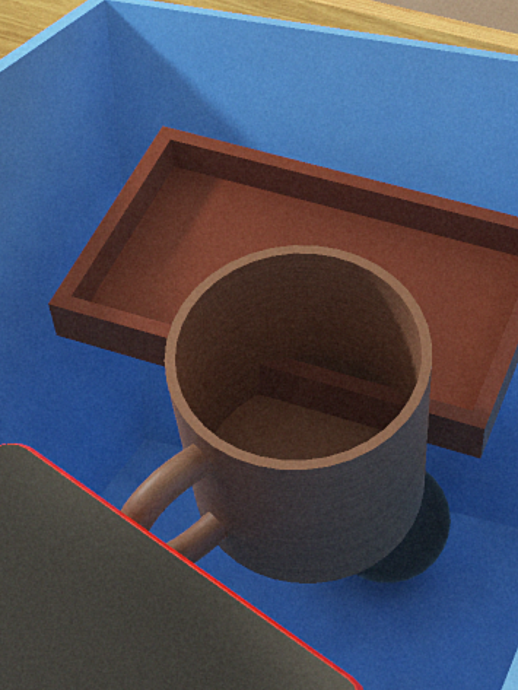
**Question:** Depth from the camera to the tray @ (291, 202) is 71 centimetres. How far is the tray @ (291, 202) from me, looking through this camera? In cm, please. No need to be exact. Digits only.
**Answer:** 71

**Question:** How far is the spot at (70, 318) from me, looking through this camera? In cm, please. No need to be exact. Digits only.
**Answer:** 65

